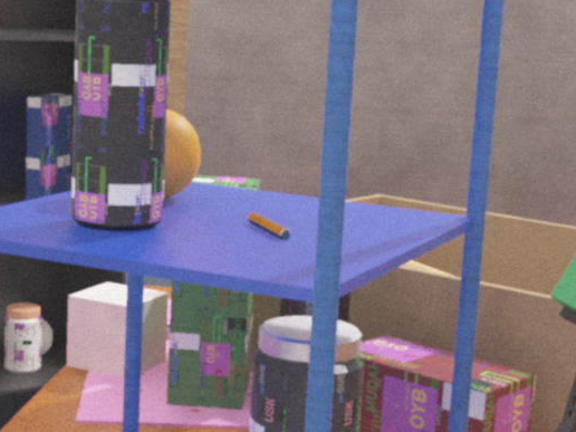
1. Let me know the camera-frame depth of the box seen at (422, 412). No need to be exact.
In camera coordinates, the box seen at (422, 412) has a depth of 97 cm.
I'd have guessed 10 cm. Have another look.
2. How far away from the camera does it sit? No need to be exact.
Seen from the camera, the box seen at (422, 412) lies at a depth of 97 cm.
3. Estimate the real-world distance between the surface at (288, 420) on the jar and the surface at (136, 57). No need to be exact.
Straight-line distance, the surface at (288, 420) on the jar to the surface at (136, 57): 25 cm.
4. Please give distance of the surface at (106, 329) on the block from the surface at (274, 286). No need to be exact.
Straight-line distance, the surface at (106, 329) on the block to the surface at (274, 286): 52 cm.
